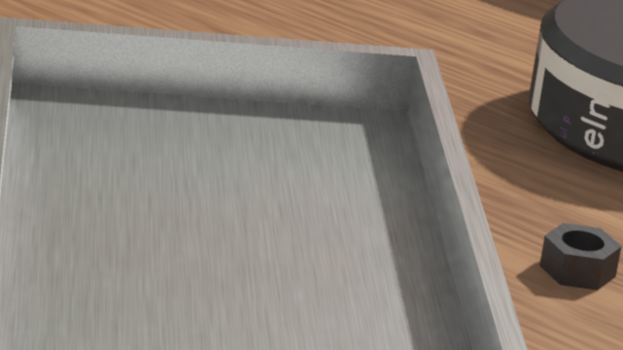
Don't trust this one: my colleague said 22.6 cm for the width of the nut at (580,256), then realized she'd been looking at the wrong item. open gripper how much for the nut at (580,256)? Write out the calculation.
Distance from the camera ~ 65.9 cm
Endpoints: (542, 251), (618, 261)
Span in pixels = sqrt((618 - 542)**2 + (261 - 251)**2) = 77 px
Focal length ~ 2310 px
True span = distance from the camera * span in pixels / focal length = 65.9 * 77 / 2310 = 2.2 cm
